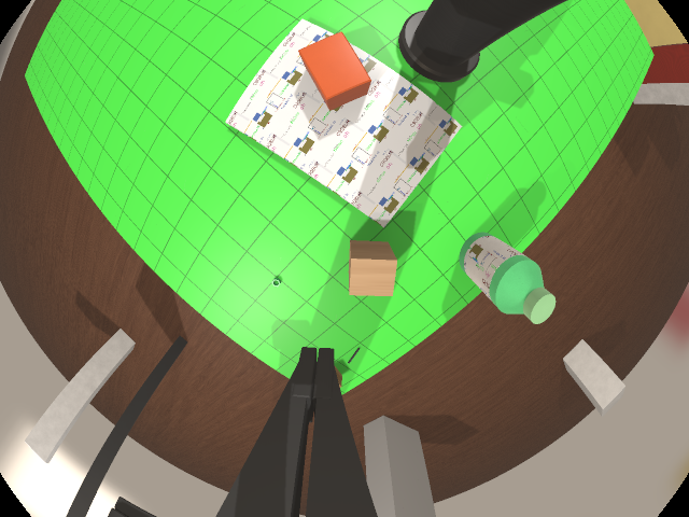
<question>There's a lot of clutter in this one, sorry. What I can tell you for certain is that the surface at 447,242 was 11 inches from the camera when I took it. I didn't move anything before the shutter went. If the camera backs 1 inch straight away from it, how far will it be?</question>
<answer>Going by the figure you gave, it's 12 inches.</answer>
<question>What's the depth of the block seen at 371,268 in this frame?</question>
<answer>9.1 inches from the camera.</answer>
